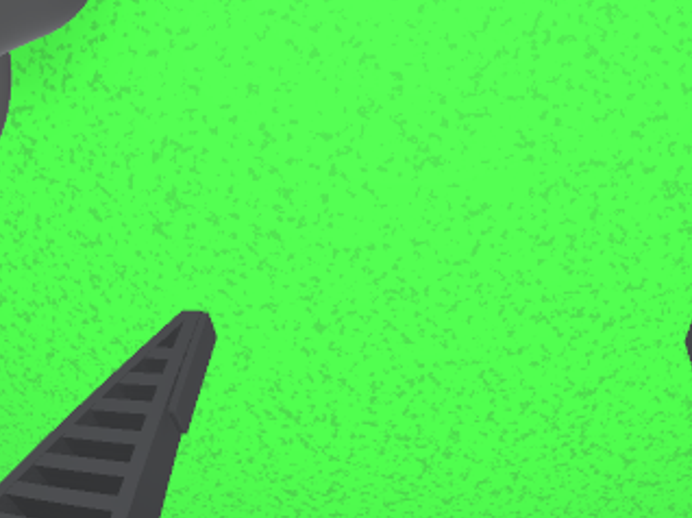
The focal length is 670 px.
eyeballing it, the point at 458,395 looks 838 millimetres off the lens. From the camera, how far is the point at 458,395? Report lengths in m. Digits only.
0.287

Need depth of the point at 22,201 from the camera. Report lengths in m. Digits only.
0.258

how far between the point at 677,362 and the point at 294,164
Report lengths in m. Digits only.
0.186

